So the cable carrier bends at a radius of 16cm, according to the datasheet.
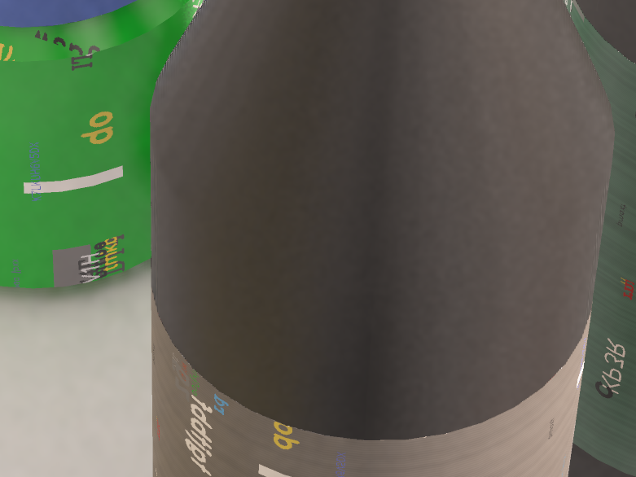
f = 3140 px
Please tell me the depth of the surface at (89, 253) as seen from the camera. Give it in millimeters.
724 millimeters or so.
